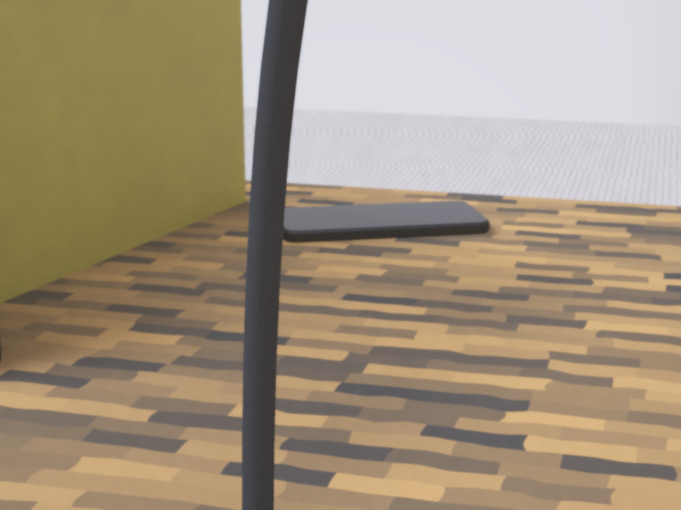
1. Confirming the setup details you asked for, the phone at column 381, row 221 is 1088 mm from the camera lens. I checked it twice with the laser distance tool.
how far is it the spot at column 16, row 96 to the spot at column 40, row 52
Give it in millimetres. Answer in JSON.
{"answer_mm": 43}
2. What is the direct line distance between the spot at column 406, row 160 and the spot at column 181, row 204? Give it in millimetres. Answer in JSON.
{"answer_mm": 4758}
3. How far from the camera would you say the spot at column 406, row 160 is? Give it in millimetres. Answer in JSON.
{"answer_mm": 5823}
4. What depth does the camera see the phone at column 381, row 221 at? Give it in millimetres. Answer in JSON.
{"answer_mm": 1088}
